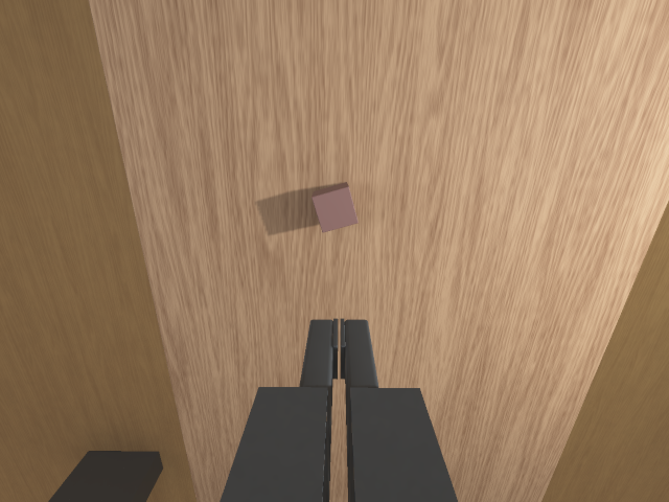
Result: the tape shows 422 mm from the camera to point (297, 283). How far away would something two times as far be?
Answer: That comes to 844 mm.
